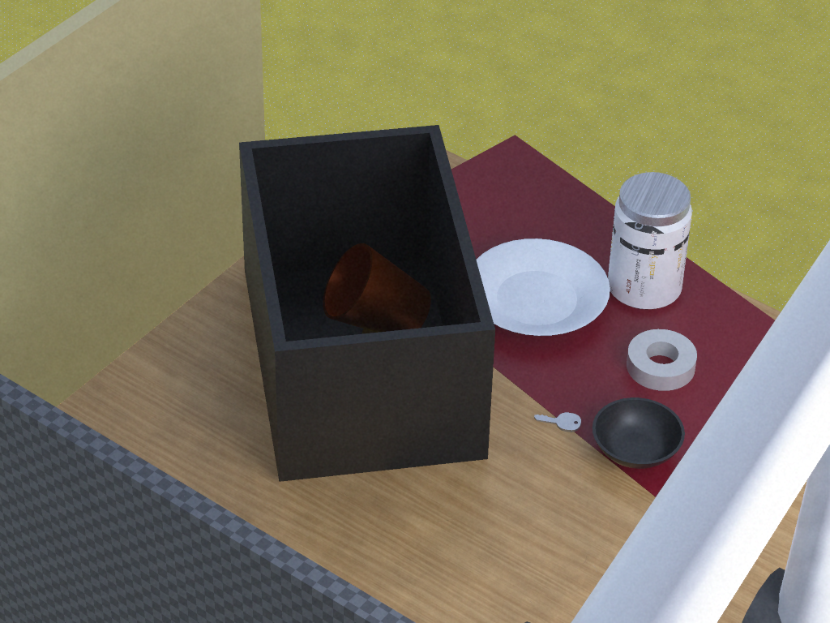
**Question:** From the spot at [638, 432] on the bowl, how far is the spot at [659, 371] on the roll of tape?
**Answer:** Roughly 0.07 meters

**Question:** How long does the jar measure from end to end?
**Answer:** Roughly 0.14 meters

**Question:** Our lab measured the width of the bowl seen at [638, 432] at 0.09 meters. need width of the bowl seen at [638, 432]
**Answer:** 0.09 meters

